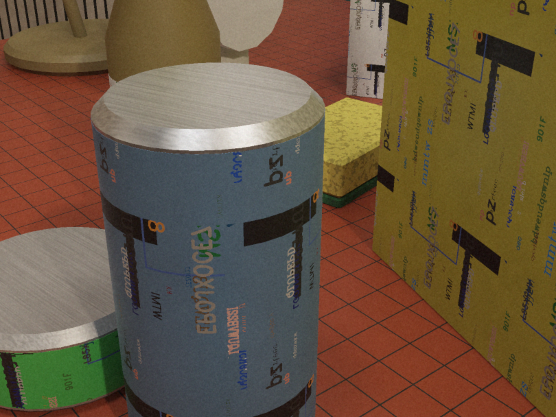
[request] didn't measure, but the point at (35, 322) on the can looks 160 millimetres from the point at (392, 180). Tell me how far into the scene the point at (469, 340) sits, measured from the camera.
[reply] about 302 millimetres
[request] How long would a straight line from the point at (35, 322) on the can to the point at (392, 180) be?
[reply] about 168 millimetres
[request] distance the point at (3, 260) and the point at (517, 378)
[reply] about 204 millimetres
